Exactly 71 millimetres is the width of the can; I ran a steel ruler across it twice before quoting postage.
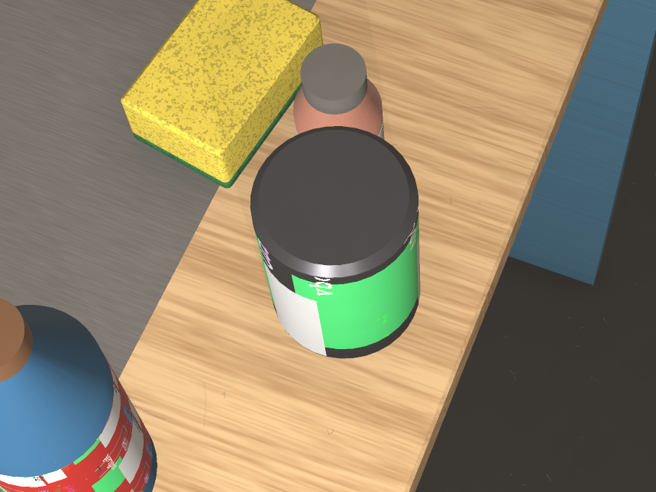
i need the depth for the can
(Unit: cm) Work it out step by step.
Physical size = 7.1 cm (from the question)
Edges: (258, 244), (418, 240)
Apparent size = sqrt((418 - 258)^2 + (244 - 240)^2) = 160 px
Focal length: about 1540 px
Distance = focal length * physical size / apparent size = 1540 * 7.1 / 160 = 68.3 cm
